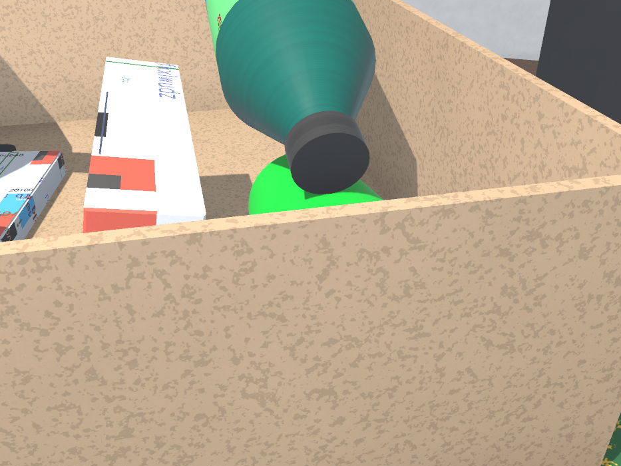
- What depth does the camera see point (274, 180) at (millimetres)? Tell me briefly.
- In camera coordinates, point (274, 180) has a depth of 277 mm.
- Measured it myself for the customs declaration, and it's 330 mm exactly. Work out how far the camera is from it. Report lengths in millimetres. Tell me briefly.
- The camera is separated from point (274, 180) by 330 mm.
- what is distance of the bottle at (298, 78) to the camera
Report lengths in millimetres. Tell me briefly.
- The camera sees the bottle at (298, 78) at a depth of 284 mm.
